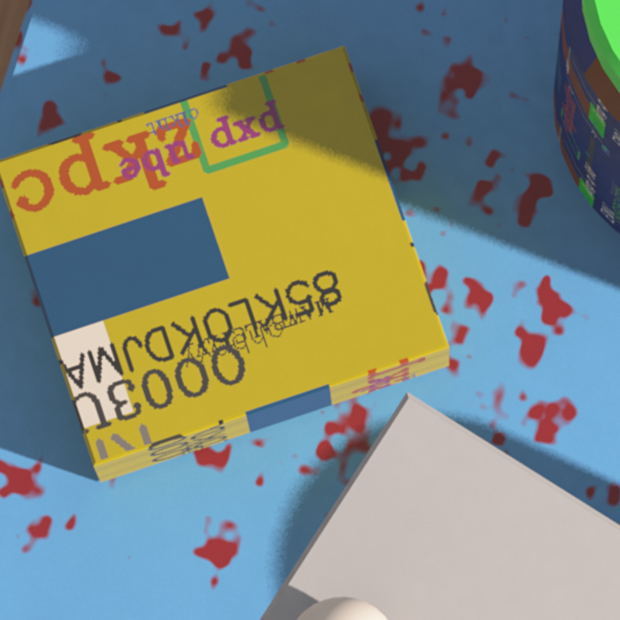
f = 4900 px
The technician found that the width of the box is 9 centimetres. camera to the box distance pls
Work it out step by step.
Actual size ≈ 9.0 cm, as given
Endpoints: (45, 322), (398, 205)
Apparent size = √((398 − 45)² + (322 − 205)²) = 372 px
Depth = focal length × actual size / apparent size = 4900 × 9.0 / 372 = 118.5 cm
